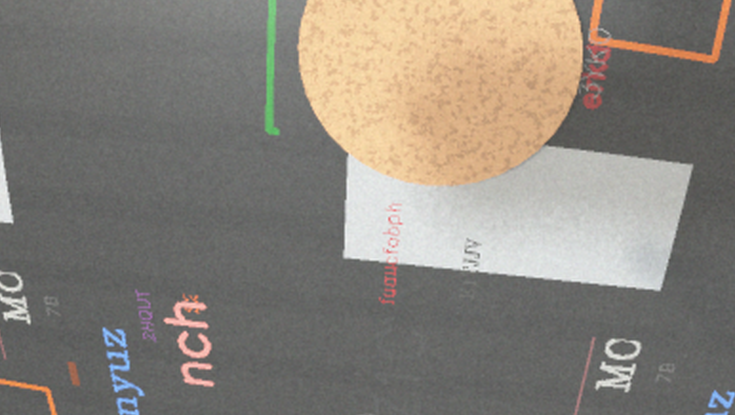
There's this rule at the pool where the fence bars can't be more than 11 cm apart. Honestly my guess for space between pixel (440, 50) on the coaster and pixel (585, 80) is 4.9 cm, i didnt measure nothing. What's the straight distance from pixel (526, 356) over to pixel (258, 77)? They're about 16.6 cm apart.
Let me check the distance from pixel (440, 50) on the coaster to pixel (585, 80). It comes to 5.5 cm.
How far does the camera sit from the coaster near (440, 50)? The camera is 28 cm from the coaster near (440, 50).
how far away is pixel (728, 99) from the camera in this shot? 27.4 cm, roughly.
